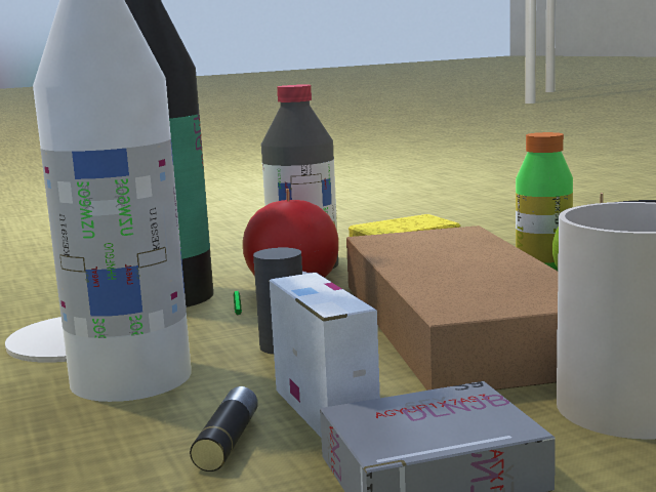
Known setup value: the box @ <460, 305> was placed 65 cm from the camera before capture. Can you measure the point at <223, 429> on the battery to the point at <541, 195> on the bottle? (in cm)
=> ~45.9 cm
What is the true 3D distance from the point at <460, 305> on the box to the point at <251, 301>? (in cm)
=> ~27.7 cm
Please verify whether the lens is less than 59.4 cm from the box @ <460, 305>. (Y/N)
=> N
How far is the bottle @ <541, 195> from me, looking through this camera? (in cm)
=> ~87.2 cm
